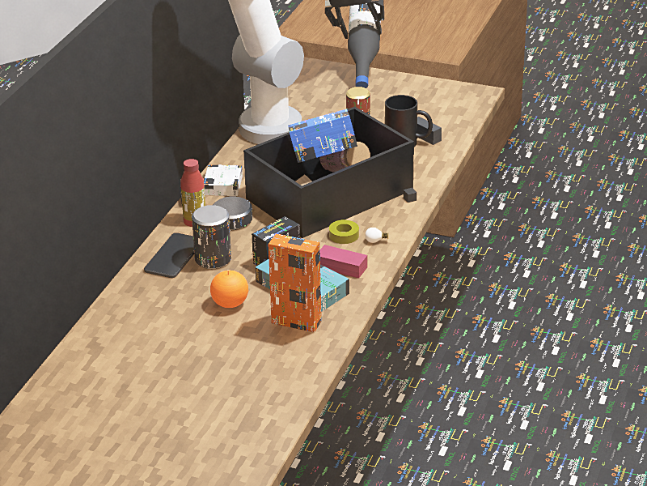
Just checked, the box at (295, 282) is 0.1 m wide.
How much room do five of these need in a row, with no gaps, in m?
0.5 m.

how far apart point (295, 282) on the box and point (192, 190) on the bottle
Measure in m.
0.44 m.

